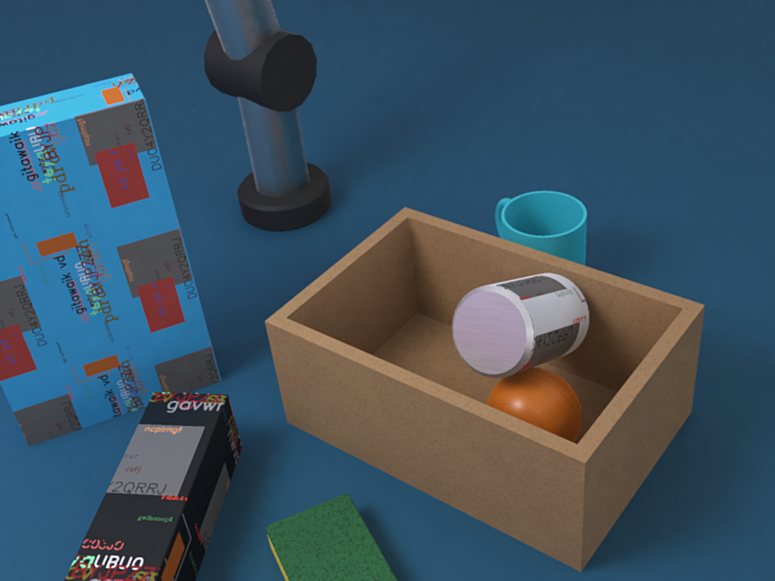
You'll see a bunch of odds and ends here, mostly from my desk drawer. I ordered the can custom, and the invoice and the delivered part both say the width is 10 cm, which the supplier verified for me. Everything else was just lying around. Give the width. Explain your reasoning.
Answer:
True size ≈ 10.0 cm (as stated)
There's nothing to calculate: the width is 10.0 cm.
